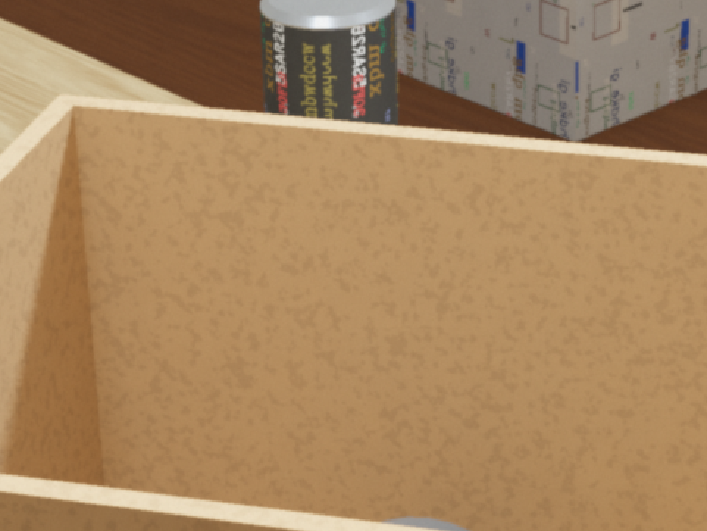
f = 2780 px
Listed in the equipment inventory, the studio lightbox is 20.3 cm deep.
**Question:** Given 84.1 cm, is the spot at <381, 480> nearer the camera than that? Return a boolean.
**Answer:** false

